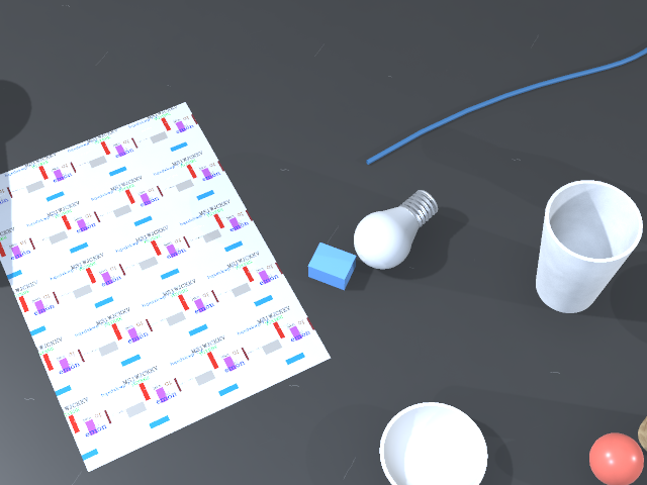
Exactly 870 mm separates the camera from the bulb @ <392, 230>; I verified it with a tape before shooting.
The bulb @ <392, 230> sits 870 mm from the camera.
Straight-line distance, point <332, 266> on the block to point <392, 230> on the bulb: 60 mm.
